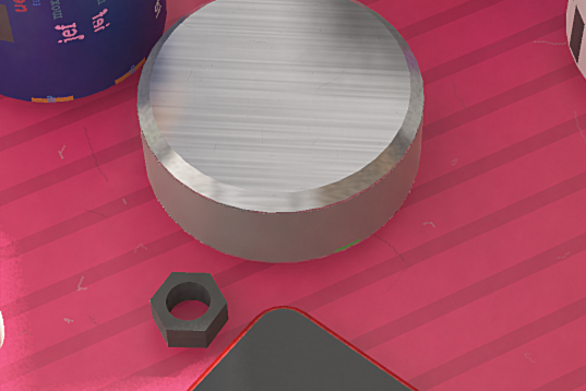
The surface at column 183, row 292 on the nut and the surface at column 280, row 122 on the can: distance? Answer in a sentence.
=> The distance from the surface at column 183, row 292 on the nut to the surface at column 280, row 122 on the can is 0.057m.
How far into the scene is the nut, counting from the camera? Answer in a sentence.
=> Measured from the camera, the nut is 0.513m away.
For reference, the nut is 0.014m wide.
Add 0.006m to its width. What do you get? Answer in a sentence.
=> That would be 0.02m.
